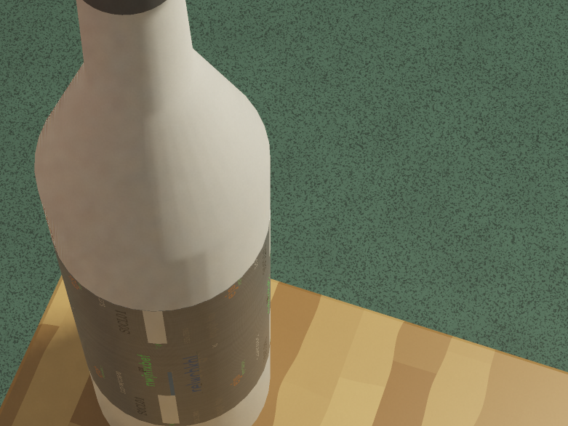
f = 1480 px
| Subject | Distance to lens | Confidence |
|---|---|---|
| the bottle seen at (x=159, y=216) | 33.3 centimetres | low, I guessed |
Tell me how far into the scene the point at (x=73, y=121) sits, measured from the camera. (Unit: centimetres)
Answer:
44.2 centimetres
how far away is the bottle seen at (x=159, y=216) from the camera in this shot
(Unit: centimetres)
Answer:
44.9 centimetres
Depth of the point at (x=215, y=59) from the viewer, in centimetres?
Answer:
152.2 centimetres
